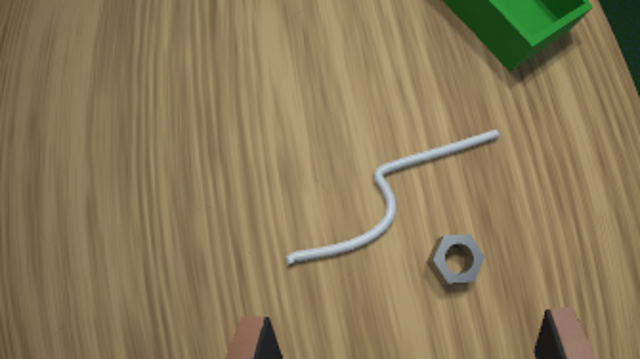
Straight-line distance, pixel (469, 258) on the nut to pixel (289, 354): 0.11 m.
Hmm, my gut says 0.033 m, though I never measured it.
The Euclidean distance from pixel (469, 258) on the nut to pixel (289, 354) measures 0.11 m.
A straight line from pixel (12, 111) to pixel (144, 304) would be 0.164 m long.
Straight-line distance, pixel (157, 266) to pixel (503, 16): 0.249 m.
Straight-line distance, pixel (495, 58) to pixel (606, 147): 0.101 m.
